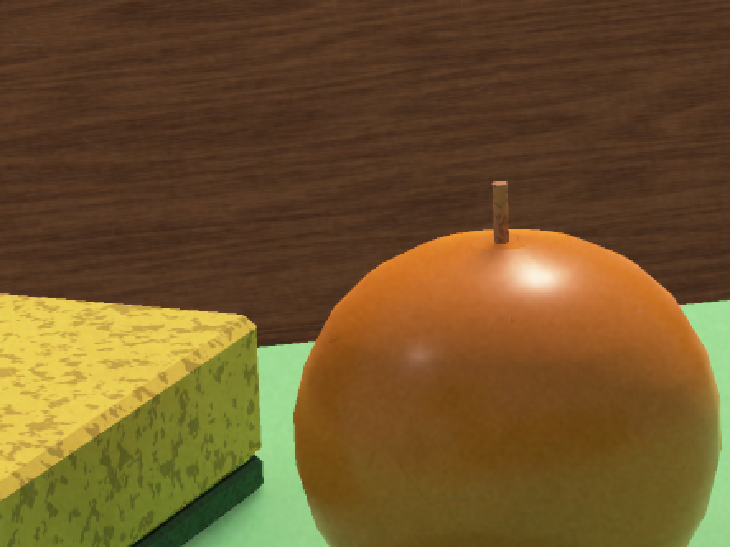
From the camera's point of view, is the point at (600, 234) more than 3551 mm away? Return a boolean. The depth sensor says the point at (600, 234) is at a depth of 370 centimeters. True
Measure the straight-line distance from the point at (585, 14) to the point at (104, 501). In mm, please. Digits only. 2635
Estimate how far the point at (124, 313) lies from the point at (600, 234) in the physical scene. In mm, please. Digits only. 2607
